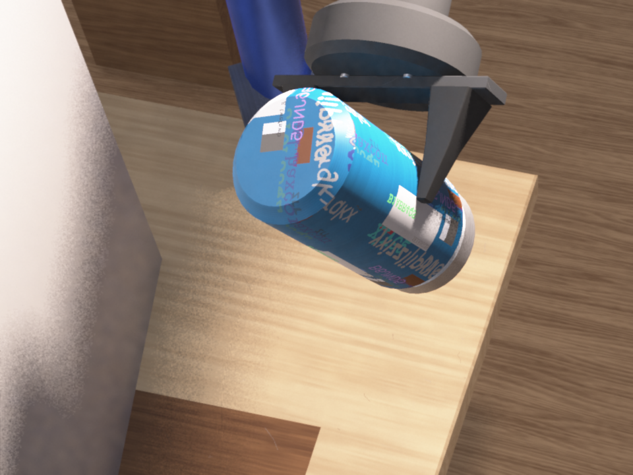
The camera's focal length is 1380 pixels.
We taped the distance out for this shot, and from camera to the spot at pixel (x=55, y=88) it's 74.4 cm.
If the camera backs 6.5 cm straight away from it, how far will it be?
80.9 cm.

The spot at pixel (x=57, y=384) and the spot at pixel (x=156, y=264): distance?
19.8 cm.

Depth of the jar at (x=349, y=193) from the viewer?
49.9 cm.

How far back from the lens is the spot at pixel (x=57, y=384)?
74.9 cm.

